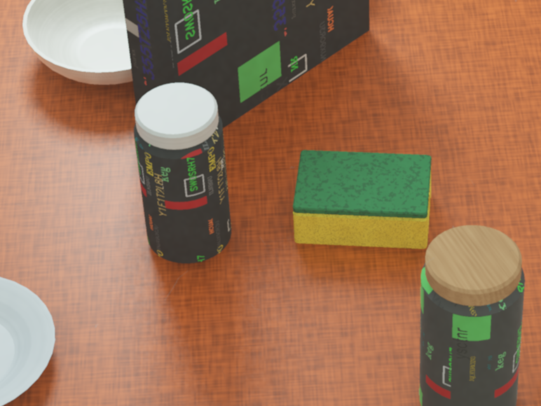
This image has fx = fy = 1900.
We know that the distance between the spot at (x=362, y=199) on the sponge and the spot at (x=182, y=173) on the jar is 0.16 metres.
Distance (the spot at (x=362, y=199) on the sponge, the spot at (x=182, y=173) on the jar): 0.16 metres
